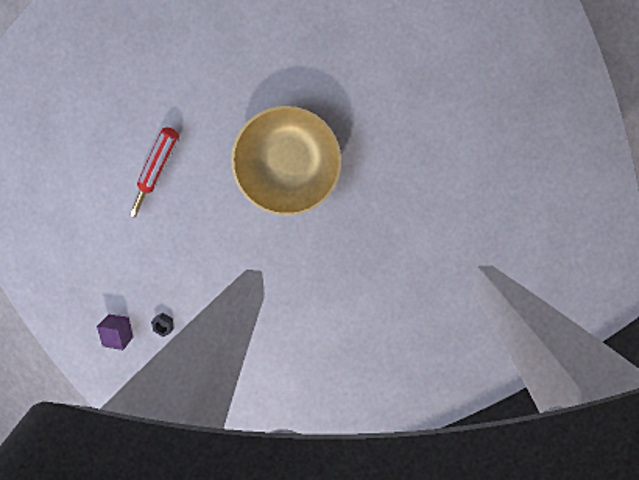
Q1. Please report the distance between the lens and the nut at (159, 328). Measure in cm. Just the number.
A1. 45.5

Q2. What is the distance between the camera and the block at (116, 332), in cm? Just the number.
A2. 43.1

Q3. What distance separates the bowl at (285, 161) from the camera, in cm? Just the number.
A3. 37.9

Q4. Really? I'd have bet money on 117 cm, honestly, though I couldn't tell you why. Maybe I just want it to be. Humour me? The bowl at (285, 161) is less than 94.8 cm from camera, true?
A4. Yep

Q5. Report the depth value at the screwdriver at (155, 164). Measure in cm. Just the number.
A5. 36.7

